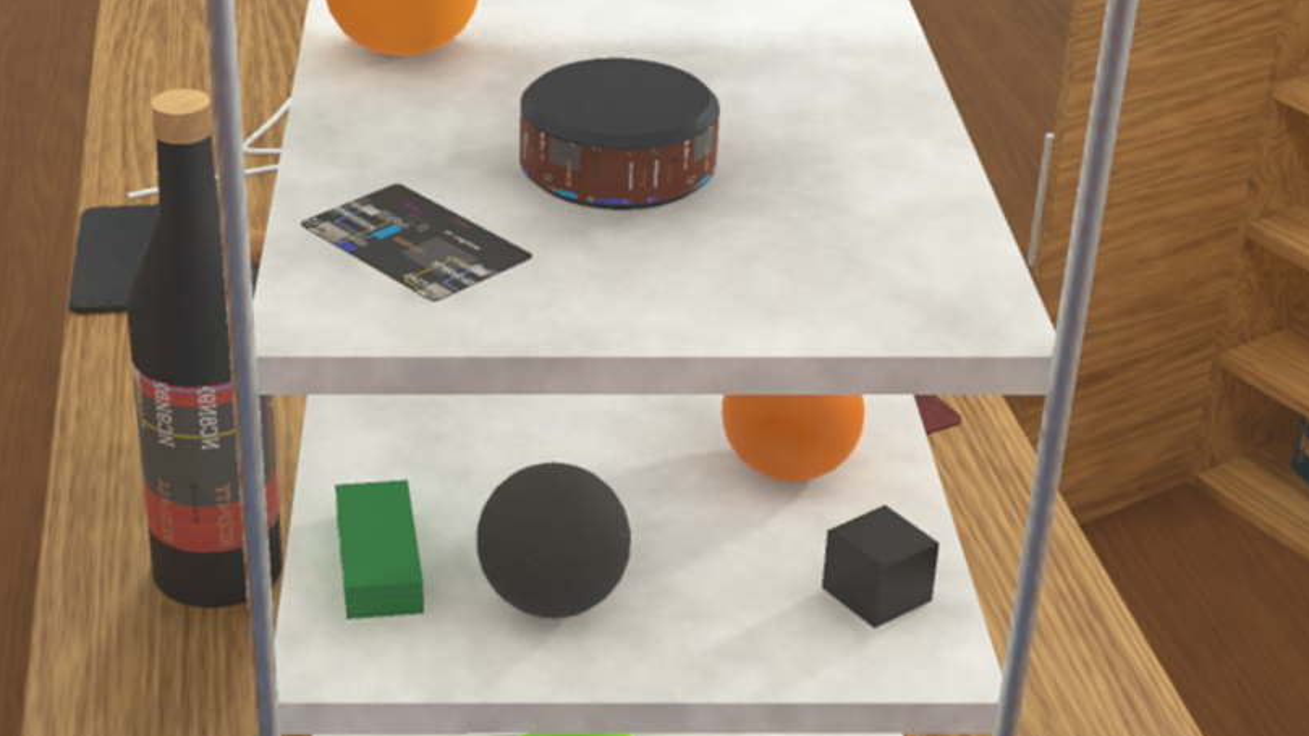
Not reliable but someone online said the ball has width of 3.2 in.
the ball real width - 2.5 in
